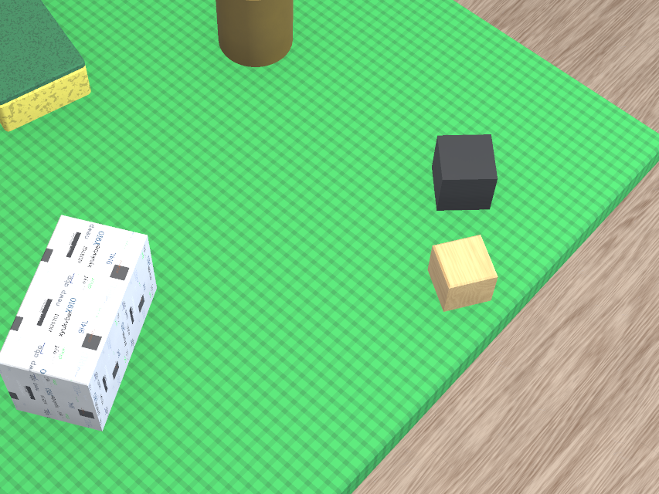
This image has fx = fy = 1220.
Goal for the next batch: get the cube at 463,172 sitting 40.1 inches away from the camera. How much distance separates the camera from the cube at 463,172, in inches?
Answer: Approx. 35.1 inches
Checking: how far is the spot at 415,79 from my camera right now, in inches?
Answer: Approx. 38.9 inches
